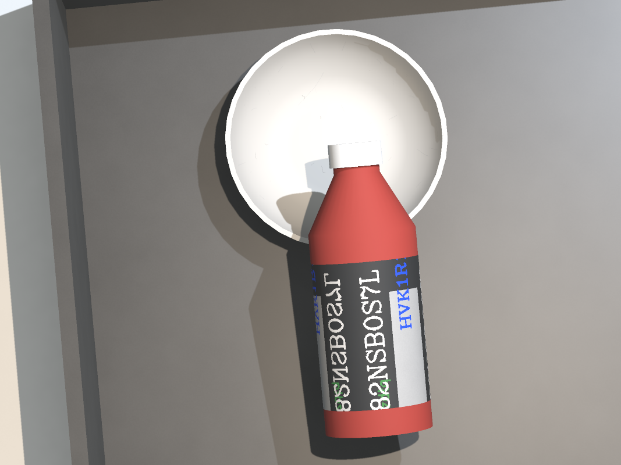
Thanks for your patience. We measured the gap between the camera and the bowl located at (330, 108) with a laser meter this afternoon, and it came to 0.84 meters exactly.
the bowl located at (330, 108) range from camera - 0.84 meters
